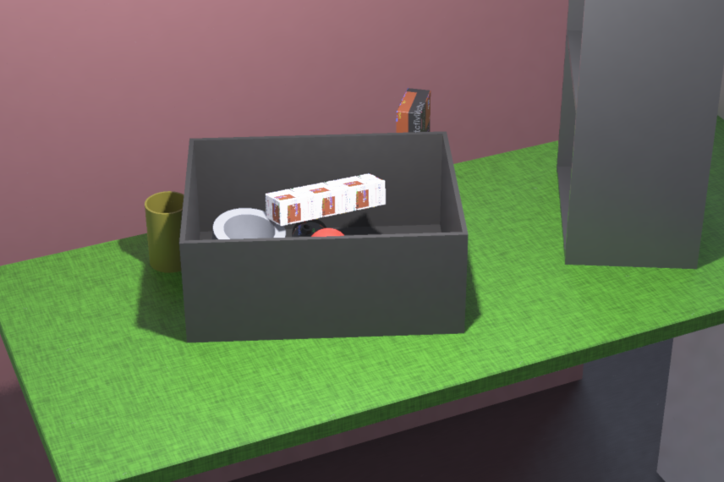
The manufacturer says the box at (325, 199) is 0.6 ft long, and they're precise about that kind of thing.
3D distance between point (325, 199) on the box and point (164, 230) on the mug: 0.8 ft
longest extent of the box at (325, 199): 0.6 ft
